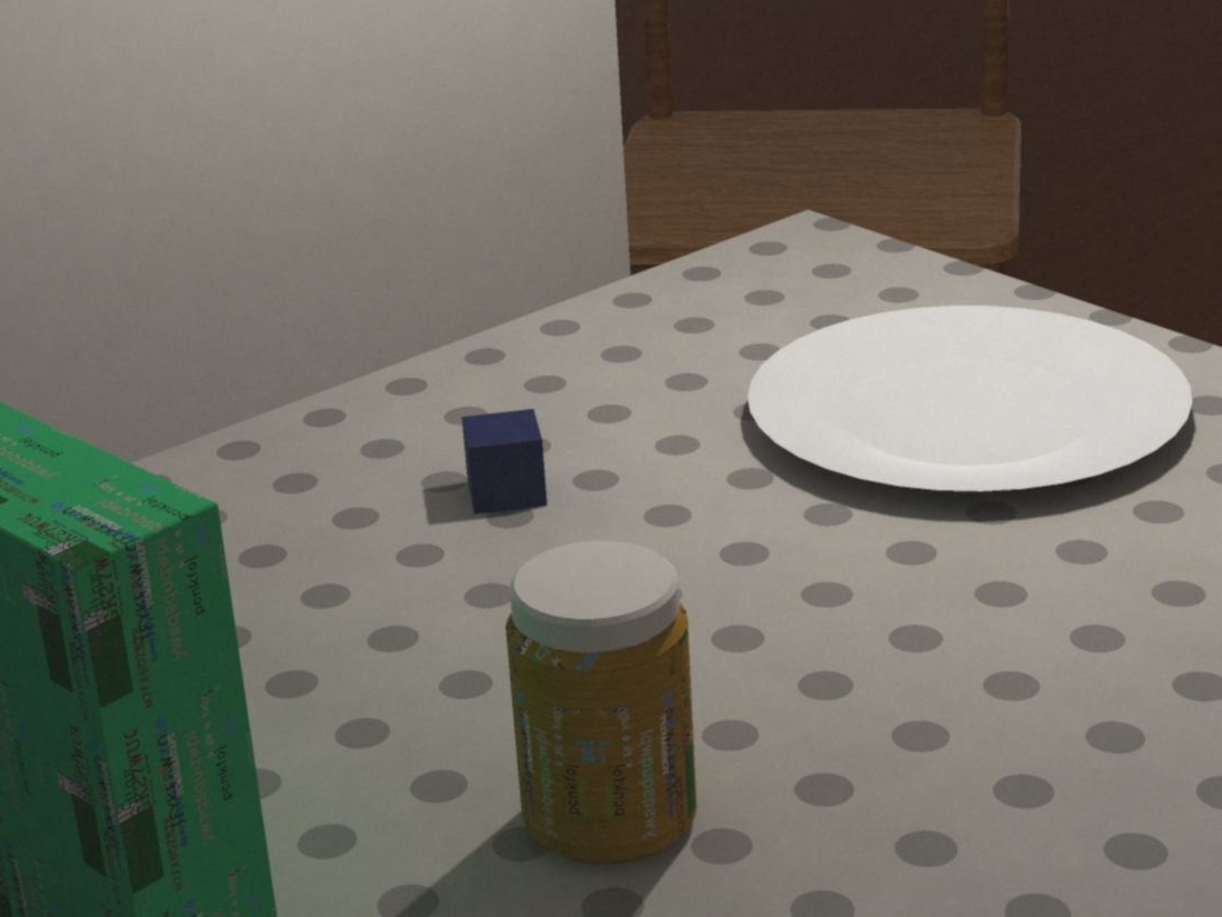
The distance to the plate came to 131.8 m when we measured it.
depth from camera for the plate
131.8 m can't be right. It looks like about 131.8 centimeters.
